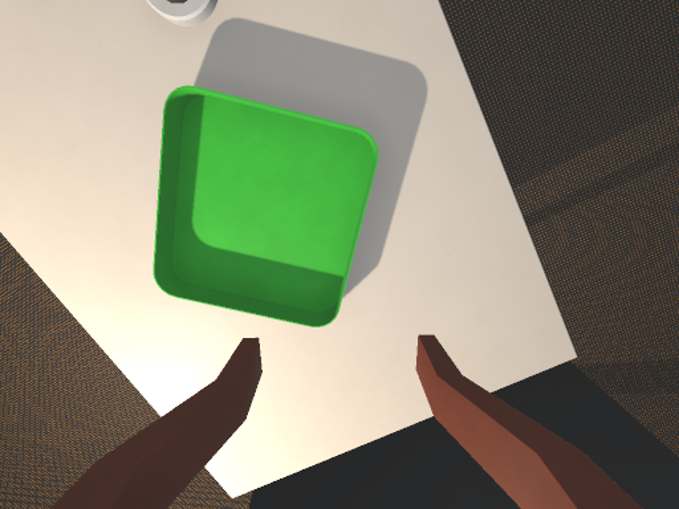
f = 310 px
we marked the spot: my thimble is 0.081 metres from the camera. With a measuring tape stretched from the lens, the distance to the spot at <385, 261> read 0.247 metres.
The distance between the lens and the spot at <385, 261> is 0.247 metres.
